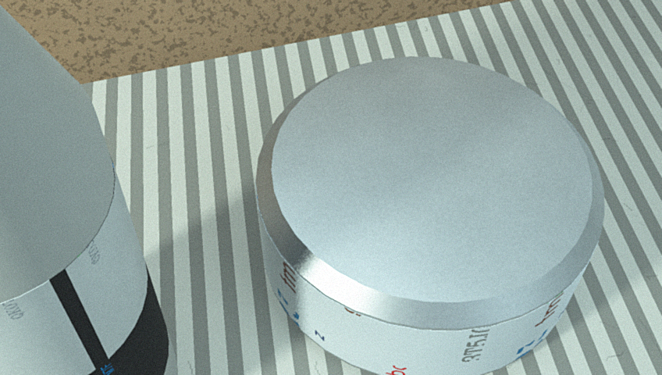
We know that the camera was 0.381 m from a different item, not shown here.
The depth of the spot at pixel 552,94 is 0.249 m.
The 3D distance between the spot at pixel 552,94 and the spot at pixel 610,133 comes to 0.023 m.
